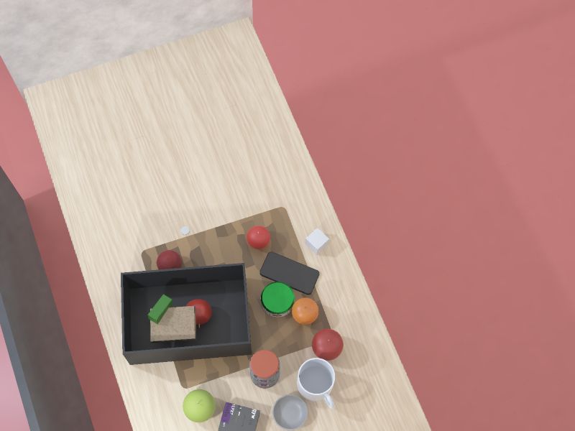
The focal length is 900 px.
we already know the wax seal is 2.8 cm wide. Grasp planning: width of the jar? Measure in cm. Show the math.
Distance ~ 209.6 cm
Opposite edges: (250, 369), (279, 369)
Size in pixels = 279 - 250 = 29 px
Real size = distance * size in pixels / focal length = 209.6 * 29 / 900 = 6.8 cm
